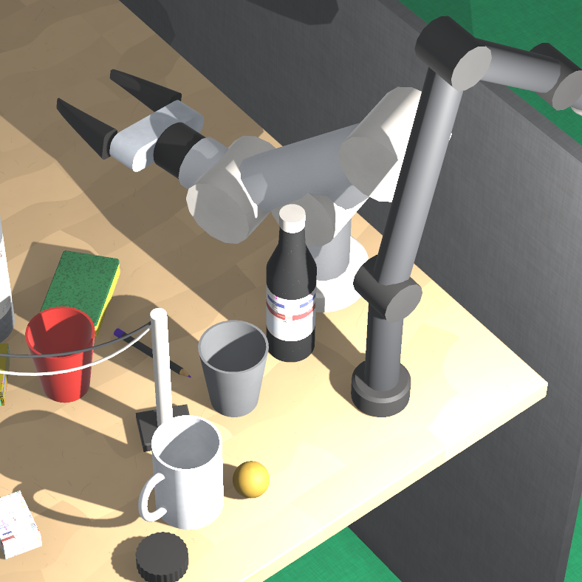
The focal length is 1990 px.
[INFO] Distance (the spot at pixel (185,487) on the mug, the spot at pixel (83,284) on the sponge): 0.38 m
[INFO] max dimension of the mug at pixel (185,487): 0.13 m
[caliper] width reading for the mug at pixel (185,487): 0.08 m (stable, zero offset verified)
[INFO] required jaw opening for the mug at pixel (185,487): 0.08 m
